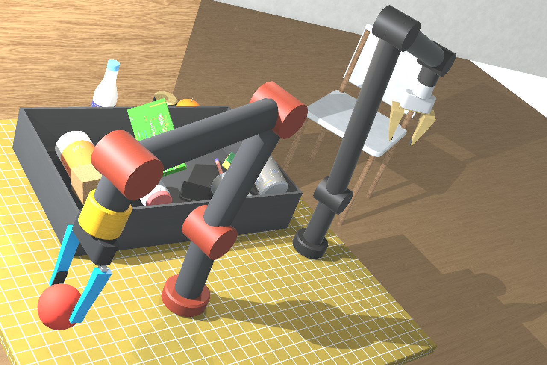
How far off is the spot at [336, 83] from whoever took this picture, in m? Somewhere near 5.16m.
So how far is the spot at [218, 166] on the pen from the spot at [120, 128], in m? I'd say 0.29m.
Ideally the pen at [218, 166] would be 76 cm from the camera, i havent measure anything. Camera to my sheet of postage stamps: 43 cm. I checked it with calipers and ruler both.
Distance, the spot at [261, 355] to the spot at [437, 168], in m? Approximately 3.28m.
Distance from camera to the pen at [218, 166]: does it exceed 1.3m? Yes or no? Yes
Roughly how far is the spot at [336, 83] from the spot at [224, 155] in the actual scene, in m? Just about 3.13m.
